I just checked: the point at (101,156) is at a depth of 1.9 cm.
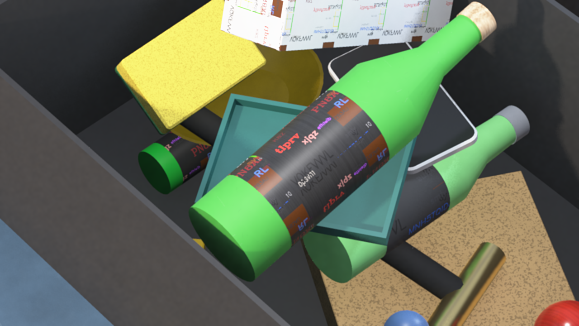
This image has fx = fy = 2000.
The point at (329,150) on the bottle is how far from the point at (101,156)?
About 0.4 metres.
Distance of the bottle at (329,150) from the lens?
1.6 metres or so.
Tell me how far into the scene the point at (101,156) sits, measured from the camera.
Roughly 1.9 metres. The 1.9 cm figure must have the wrong number or unit.
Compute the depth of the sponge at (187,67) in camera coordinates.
Looks like 1.7 metres.
